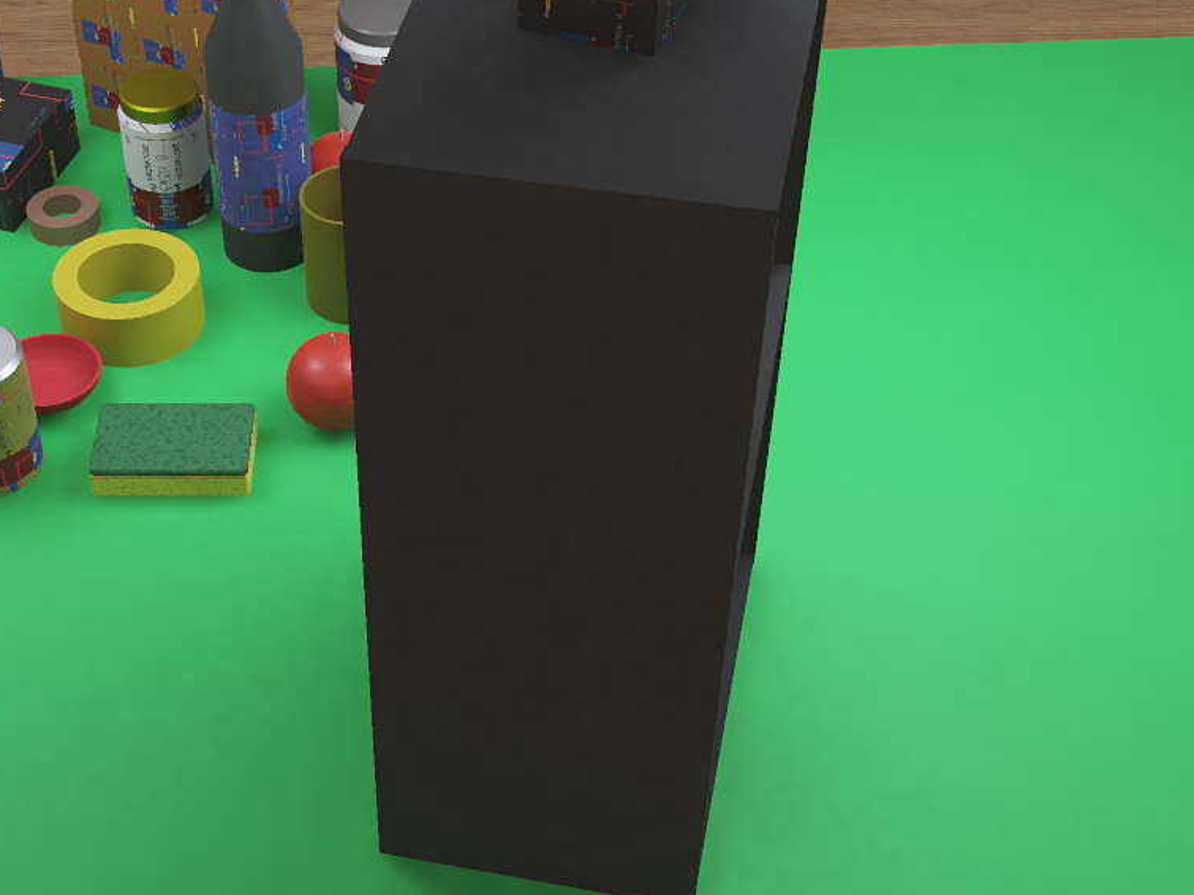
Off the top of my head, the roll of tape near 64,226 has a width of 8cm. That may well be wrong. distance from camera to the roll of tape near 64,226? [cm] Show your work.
Physical size ~ 5.7 cm
Edge pixels: (29, 222), (98, 208)
Size in the image = sqrt((98 - 29)**2 + (222 - 208)**2) = 70 px
Focal length ~ 2110 px
Distance from the camera = focal length * physical size / size in the image = 2110 * 5.7 / 70 = 171.8 cm
